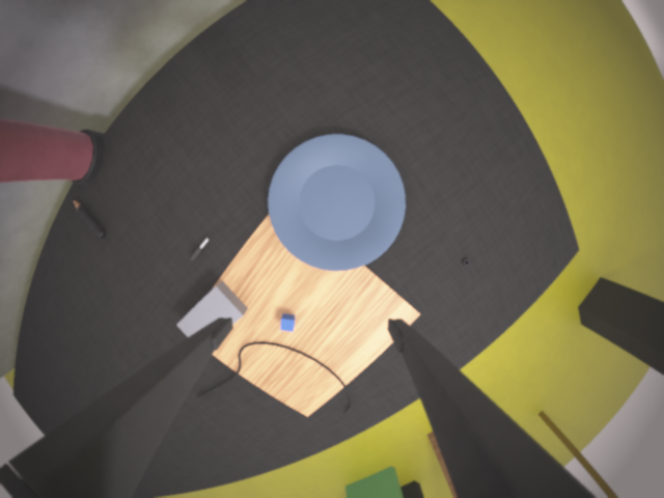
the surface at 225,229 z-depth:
32 centimetres
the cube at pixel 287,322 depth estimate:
33 centimetres
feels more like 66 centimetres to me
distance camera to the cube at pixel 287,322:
33 centimetres
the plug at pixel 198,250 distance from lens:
32 centimetres
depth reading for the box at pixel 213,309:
32 centimetres
